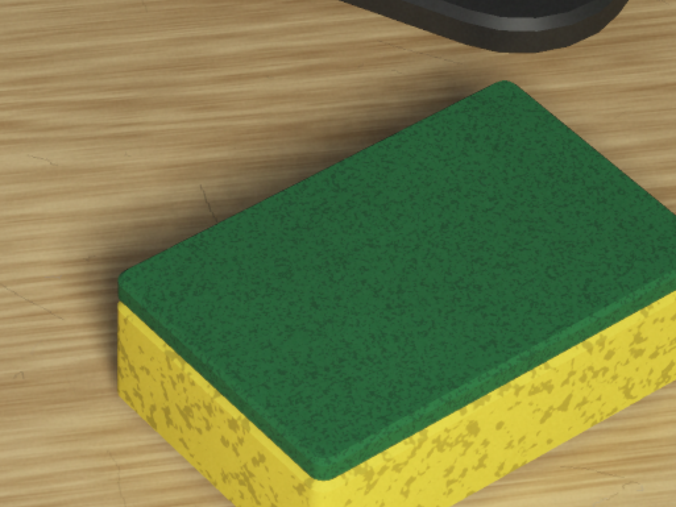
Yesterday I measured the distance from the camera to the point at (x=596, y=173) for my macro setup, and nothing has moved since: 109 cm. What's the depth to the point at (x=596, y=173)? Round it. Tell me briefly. That's 109 cm.
